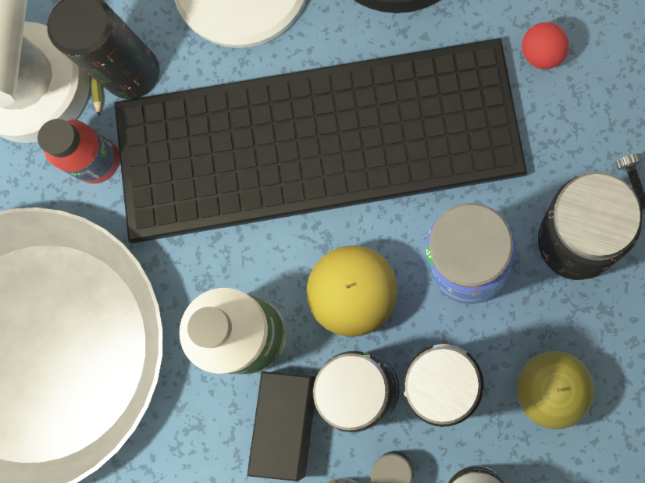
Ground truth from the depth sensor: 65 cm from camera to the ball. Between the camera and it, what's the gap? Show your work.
Distance ≈ 65.0 cm, as given
So the depth is 65.0 cm.
